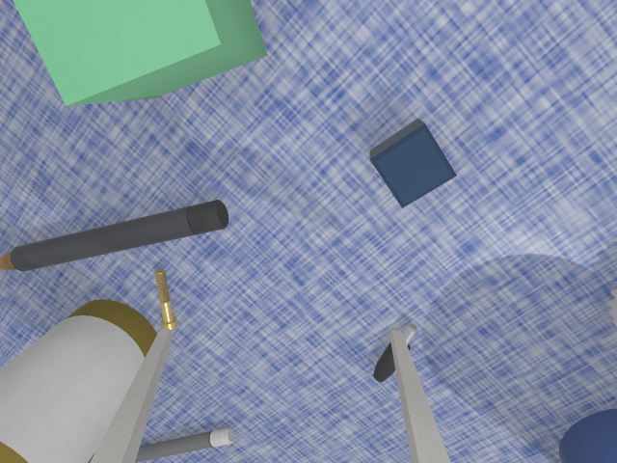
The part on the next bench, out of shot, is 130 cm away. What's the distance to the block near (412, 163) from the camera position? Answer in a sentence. It's roughly 13.3 cm from the lens.
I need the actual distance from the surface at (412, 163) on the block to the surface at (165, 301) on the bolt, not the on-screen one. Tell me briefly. ~13.4 cm
